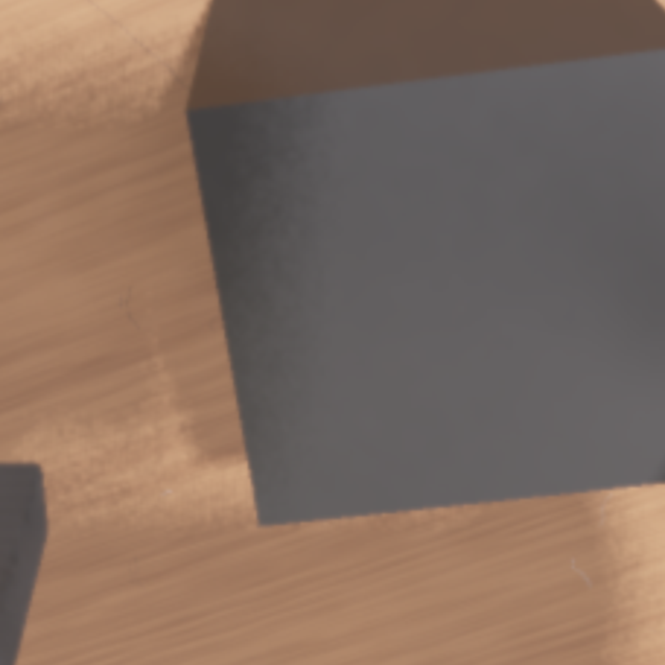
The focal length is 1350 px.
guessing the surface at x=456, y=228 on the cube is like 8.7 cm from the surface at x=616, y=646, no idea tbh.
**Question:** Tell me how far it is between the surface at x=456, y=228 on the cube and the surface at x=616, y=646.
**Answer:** 10.4 cm

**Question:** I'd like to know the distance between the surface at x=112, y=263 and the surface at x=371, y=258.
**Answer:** 6 cm

